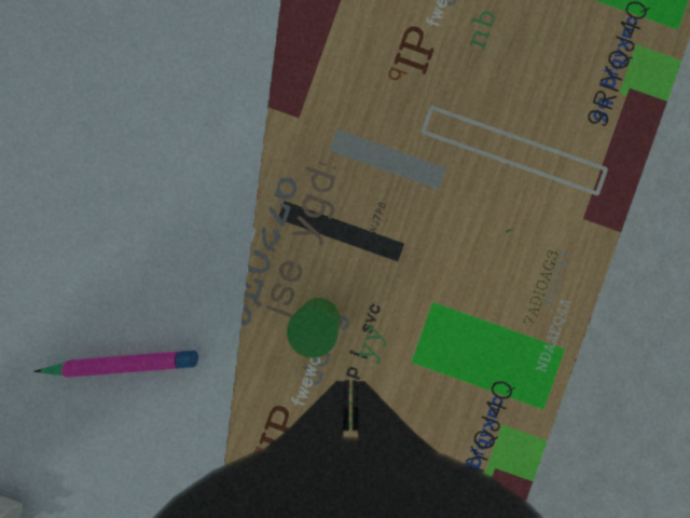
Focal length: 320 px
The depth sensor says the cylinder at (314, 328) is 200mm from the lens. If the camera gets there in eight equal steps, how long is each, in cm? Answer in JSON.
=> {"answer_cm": 2.5}
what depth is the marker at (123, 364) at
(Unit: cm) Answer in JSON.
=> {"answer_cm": 23.6}
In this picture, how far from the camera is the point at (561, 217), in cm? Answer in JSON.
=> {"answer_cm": 25}
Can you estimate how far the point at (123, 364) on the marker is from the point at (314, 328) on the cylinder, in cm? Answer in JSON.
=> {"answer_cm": 15.4}
